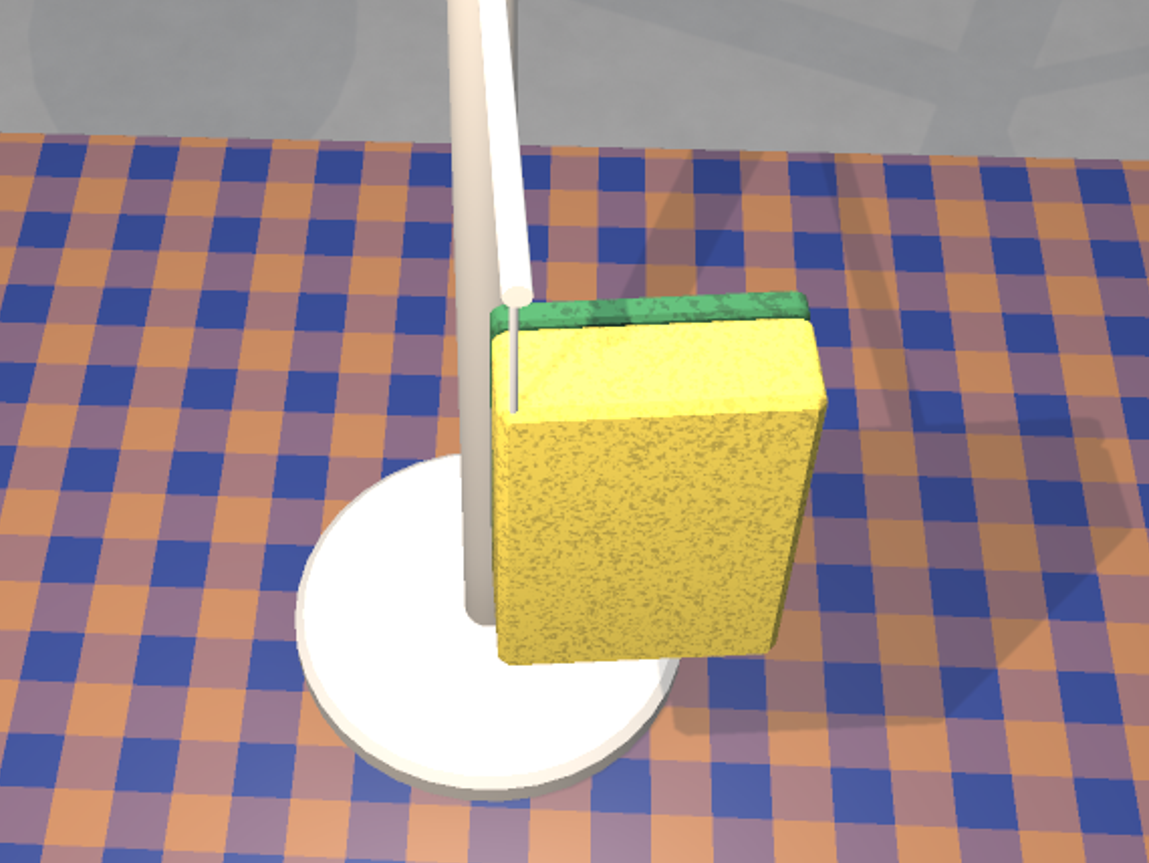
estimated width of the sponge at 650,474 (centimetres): 6.2
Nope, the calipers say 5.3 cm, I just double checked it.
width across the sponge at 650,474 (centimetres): 5.3
